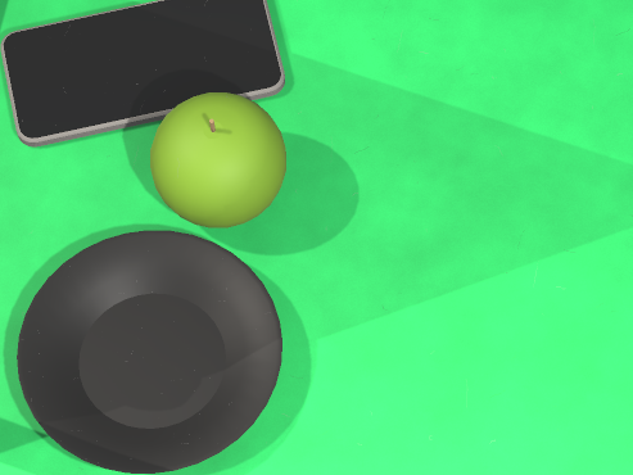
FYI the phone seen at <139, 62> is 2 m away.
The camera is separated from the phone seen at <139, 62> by 2 m.
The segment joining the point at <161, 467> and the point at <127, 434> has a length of 0.04 m.
